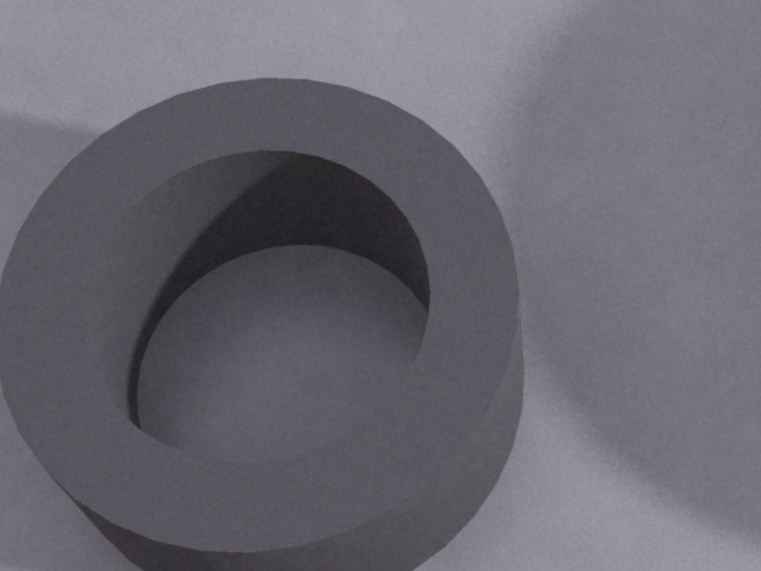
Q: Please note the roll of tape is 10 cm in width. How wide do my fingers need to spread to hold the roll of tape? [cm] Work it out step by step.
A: Physical size ≈ 10.0 cm, as given
Answer: 10.0 cm
